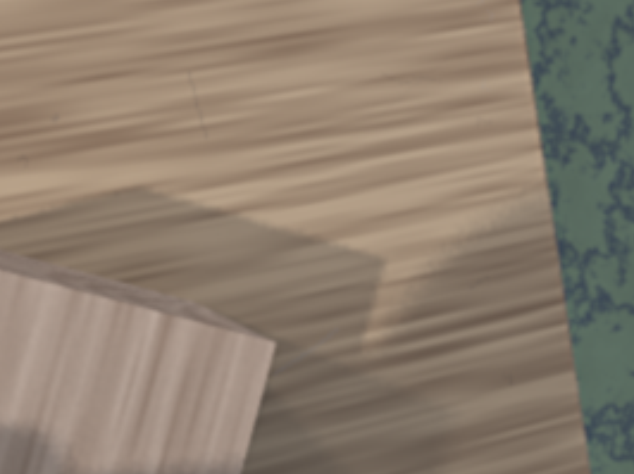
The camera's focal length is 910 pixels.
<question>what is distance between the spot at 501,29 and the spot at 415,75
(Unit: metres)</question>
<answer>0.021</answer>
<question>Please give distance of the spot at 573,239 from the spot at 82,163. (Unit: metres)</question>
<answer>0.846</answer>
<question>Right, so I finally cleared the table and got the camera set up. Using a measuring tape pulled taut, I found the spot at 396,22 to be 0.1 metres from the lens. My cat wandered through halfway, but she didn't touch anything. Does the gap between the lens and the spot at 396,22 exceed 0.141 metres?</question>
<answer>no</answer>
